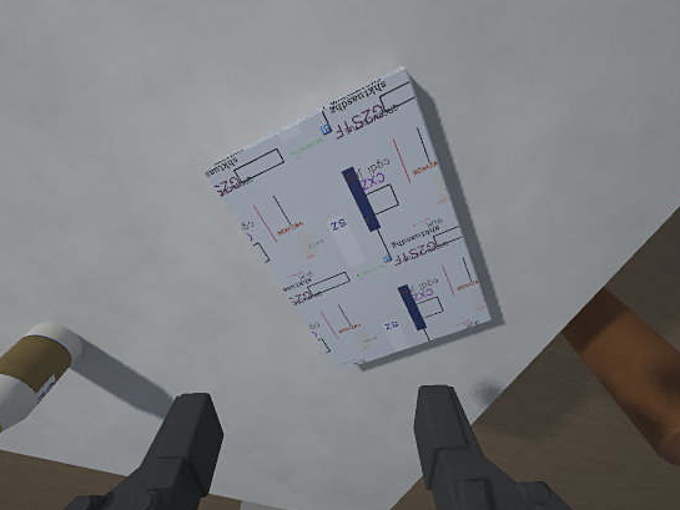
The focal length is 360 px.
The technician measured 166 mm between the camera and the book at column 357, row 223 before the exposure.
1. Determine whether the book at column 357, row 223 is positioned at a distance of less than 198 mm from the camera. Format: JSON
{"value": true}
